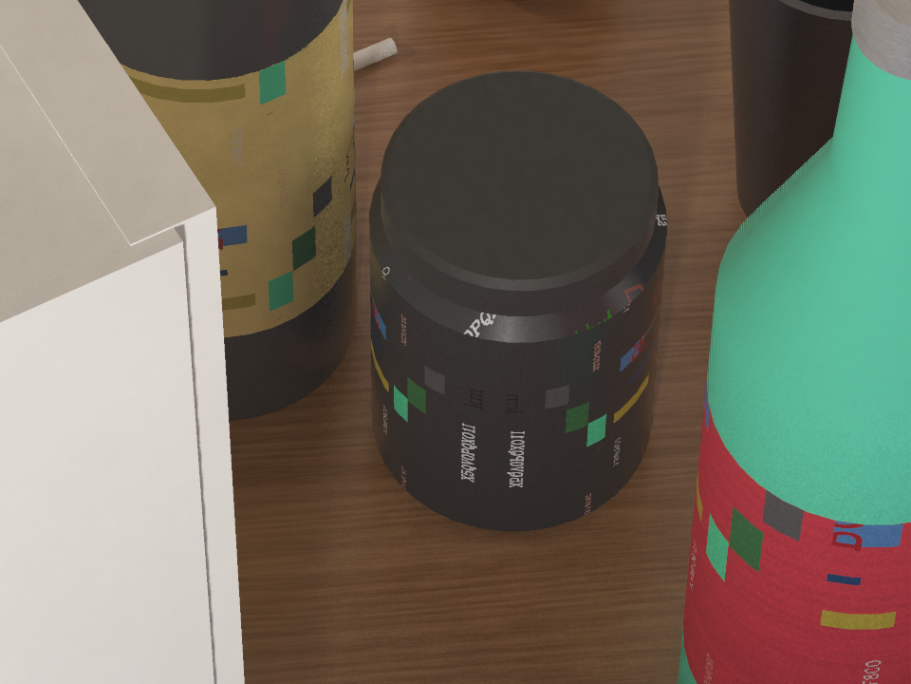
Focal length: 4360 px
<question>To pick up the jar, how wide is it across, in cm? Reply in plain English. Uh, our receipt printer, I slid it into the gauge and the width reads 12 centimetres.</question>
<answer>For the jar, the width is 7.5 centimetres.</answer>
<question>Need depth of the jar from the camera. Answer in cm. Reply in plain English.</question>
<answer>Measured from the camera, the jar is 109.8 centimetres away.</answer>
